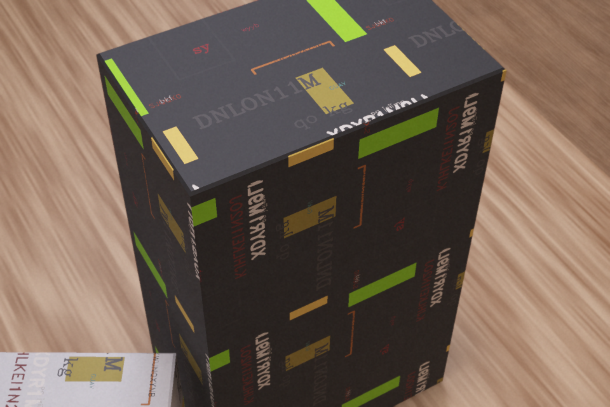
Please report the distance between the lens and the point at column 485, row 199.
around 468 millimeters
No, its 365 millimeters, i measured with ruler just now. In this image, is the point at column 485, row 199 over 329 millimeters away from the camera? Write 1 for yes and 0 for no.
1
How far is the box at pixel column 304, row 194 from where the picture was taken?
around 211 millimeters
